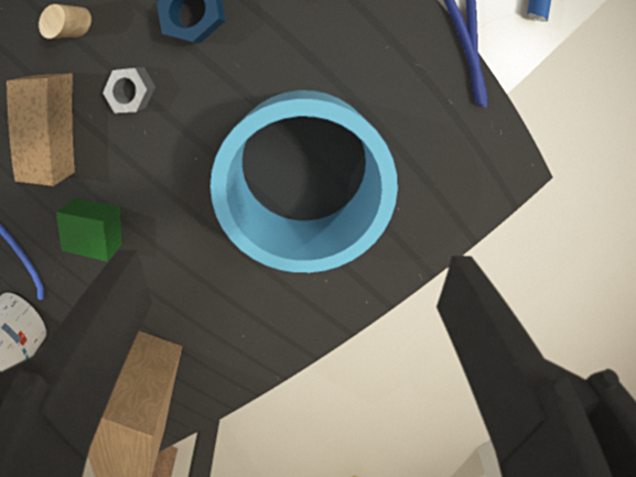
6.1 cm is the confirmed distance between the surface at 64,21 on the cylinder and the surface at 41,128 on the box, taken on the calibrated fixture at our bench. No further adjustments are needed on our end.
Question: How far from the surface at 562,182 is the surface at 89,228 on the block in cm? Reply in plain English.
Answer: Straight line: 110.3 cm.

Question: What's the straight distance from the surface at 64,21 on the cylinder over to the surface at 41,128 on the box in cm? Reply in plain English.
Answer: Straight line: 6.1 cm.

